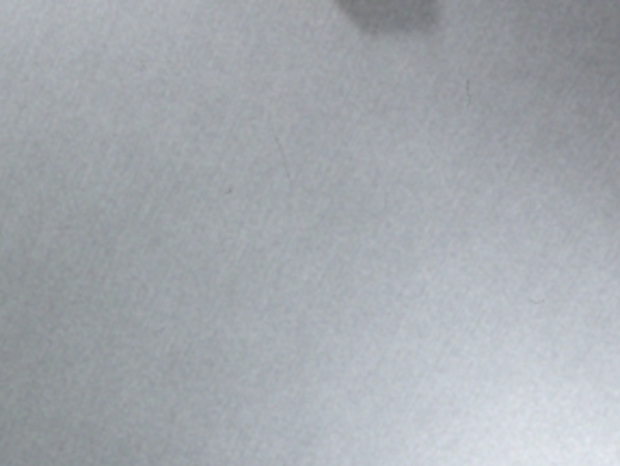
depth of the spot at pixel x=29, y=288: 35.8cm
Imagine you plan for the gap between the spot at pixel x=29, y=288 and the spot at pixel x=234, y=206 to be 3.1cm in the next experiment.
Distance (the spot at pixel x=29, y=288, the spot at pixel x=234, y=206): 9cm
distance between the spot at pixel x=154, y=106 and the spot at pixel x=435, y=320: 14.4cm
